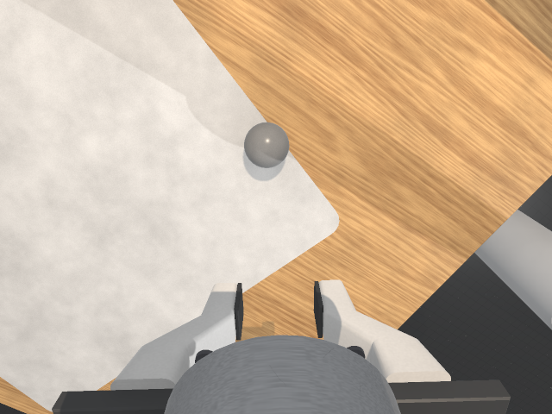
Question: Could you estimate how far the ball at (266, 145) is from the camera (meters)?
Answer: 0.309 m.

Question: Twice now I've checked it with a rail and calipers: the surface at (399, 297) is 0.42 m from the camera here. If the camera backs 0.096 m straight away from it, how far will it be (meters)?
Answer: 0.516 m.

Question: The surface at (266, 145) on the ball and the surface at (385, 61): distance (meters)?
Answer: 0.128 m.

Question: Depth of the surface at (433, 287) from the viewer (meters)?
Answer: 0.415 m.

